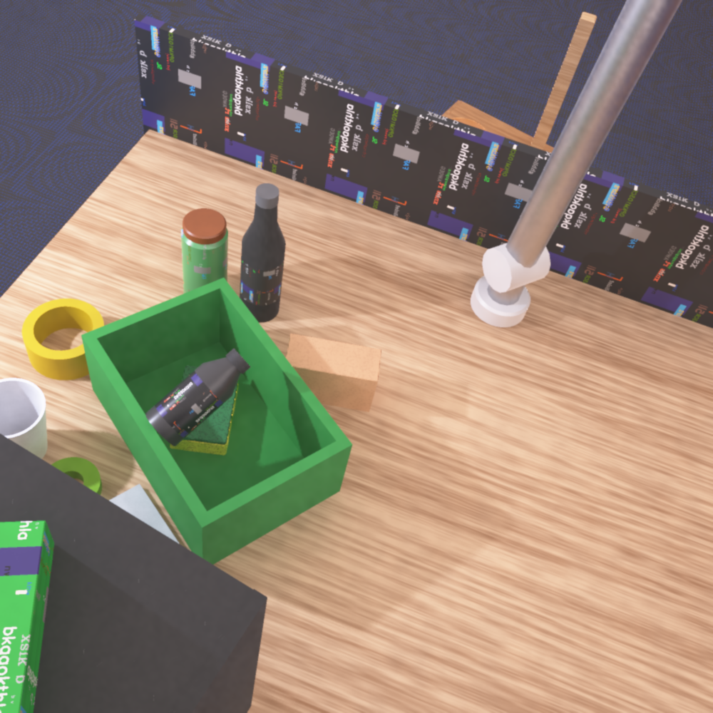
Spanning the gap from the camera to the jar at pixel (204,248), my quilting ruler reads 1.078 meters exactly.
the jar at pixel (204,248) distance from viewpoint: 1.078 meters
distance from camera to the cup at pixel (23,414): 1.002 meters
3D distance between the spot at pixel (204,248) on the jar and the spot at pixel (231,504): 0.375 meters
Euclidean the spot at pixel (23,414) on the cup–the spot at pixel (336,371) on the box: 0.399 meters
